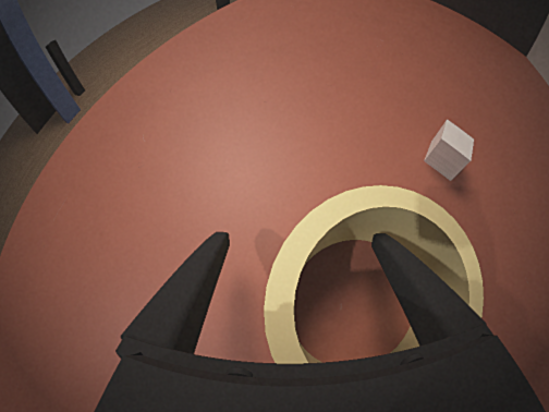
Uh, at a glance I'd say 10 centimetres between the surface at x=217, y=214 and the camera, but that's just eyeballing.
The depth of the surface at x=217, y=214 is 14 centimetres.
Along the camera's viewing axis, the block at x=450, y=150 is 13 centimetres out.
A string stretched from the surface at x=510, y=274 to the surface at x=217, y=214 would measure 23 centimetres.
